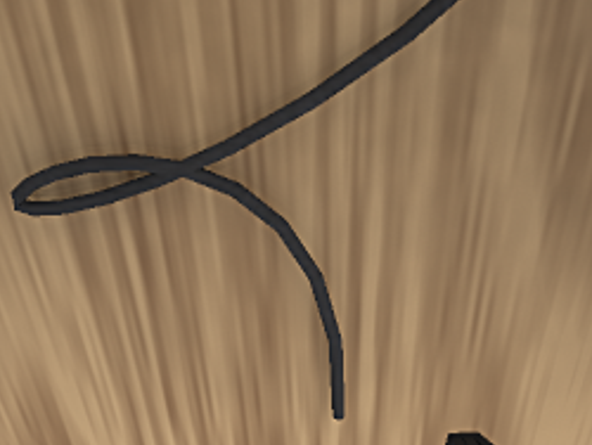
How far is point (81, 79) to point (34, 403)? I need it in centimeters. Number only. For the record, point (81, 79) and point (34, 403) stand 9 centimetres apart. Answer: 9
